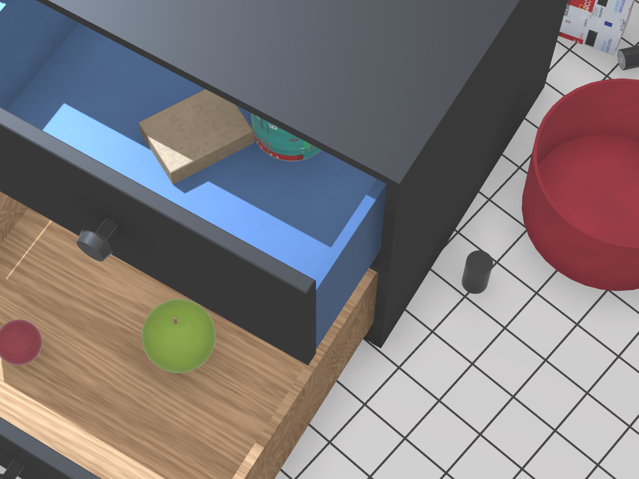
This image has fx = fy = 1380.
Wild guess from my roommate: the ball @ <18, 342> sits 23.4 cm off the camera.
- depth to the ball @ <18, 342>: 118.1 cm
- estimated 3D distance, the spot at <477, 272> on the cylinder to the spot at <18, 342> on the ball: 40.2 cm
